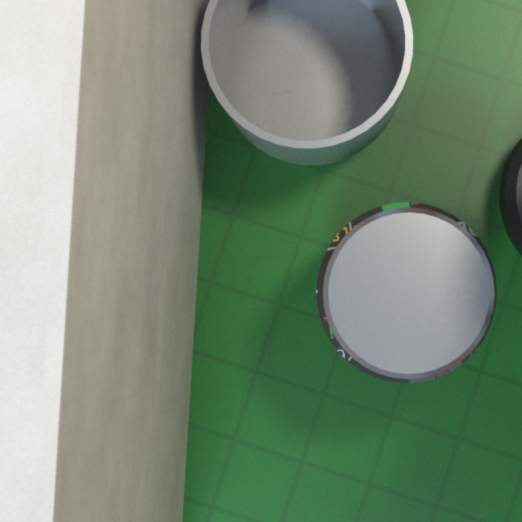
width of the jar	0.07 metres
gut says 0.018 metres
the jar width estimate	0.07 metres
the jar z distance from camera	0.587 metres
